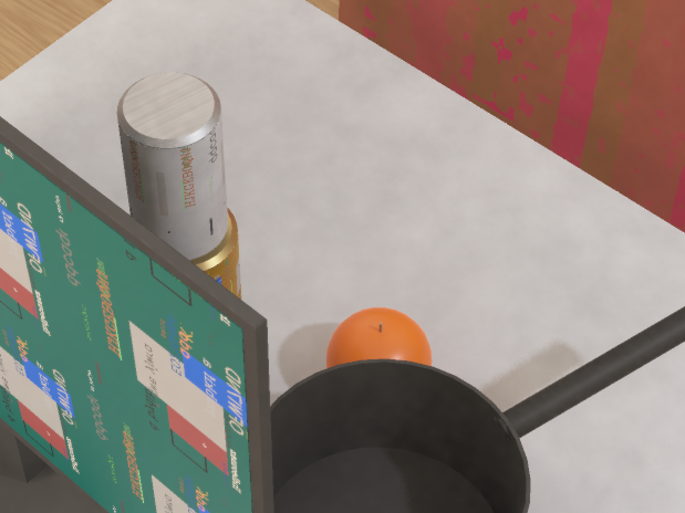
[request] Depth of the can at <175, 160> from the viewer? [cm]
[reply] 106.3
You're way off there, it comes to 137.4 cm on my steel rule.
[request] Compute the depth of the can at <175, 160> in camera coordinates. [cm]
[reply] 137.4
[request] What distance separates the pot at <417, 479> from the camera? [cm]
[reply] 167.2
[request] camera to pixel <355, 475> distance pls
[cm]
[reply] 167.4
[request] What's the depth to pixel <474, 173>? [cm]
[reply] 193
